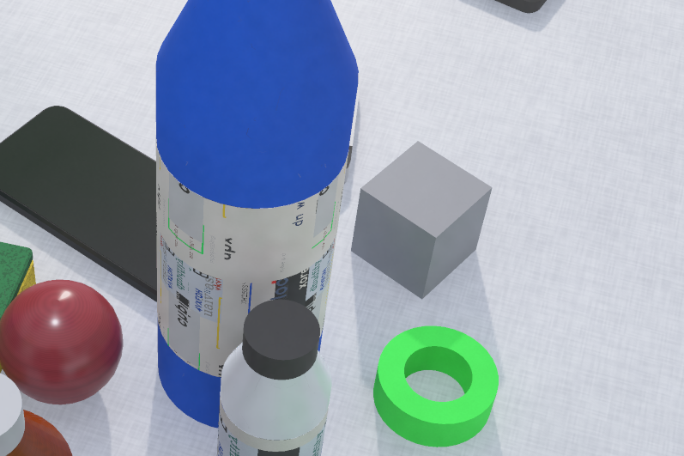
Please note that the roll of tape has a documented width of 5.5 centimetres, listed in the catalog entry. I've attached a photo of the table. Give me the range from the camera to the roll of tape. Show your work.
Real size = 5.5 cm (from the question)
Edge pixels: (377, 371), (493, 401)
Size in pixels = √((493 − 377)² + (401 − 371)²) = 120 px
Focal length ≈ 1390 px
Distance = focal length × real size / size in pixels = 1390 × 5.5 / 120 = 63.7 cm
